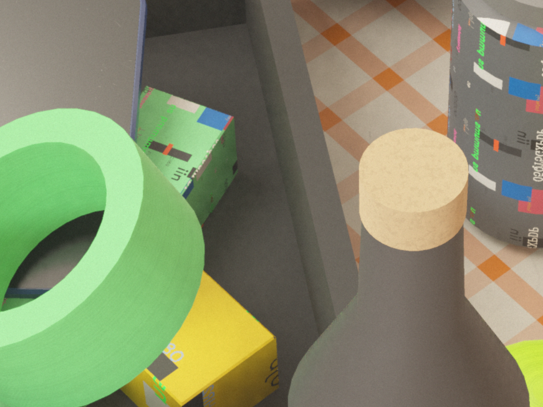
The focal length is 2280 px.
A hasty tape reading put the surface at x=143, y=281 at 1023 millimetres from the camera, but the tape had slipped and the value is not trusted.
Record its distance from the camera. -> 837 millimetres.
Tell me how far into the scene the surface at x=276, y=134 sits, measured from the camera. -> 1003 millimetres.
